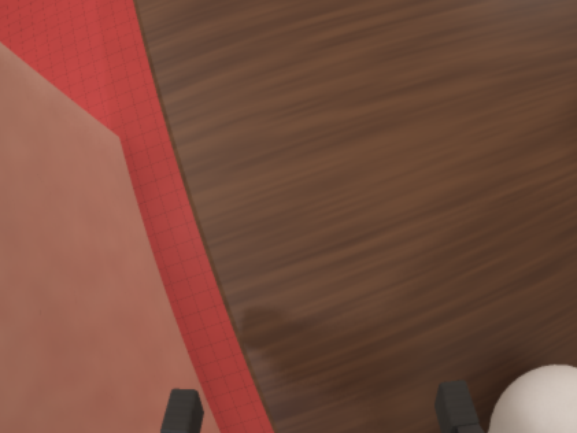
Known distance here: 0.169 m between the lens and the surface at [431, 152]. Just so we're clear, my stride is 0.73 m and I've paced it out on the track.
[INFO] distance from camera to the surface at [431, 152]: 0.169 m
